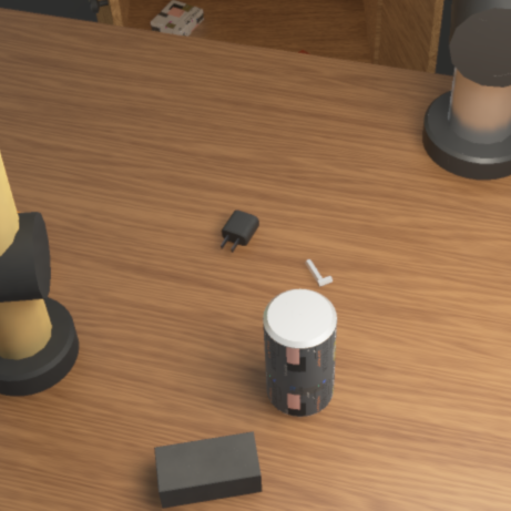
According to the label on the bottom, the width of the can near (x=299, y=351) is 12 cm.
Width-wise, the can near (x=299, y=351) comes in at 12 cm.
